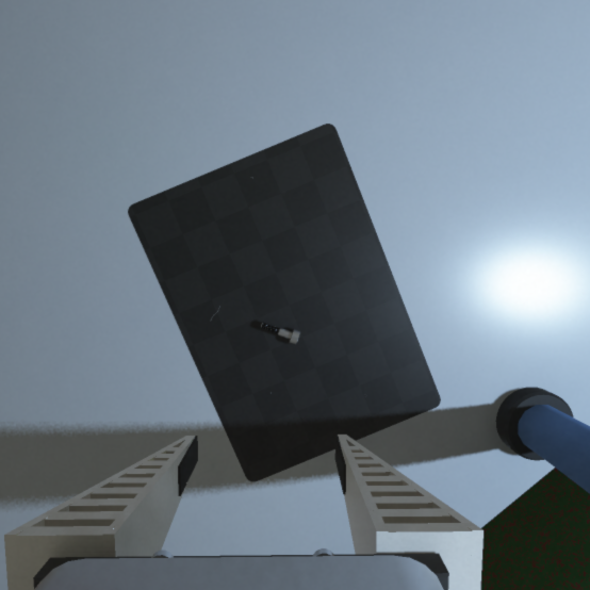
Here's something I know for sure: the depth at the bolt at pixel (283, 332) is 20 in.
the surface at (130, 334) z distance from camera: 21 in
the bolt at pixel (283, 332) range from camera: 20 in
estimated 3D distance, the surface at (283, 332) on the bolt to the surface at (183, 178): 11 in
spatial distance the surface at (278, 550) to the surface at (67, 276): 22 in
